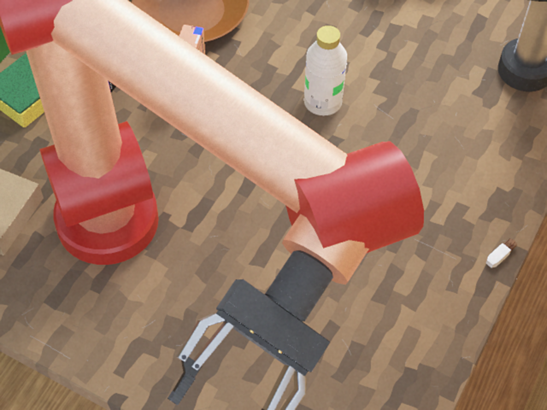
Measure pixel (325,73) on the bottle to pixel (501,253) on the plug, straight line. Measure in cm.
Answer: 32.7
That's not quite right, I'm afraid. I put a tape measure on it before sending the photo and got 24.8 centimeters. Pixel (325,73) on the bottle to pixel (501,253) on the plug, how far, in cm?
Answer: 24.8
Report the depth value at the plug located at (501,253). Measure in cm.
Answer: 95.6
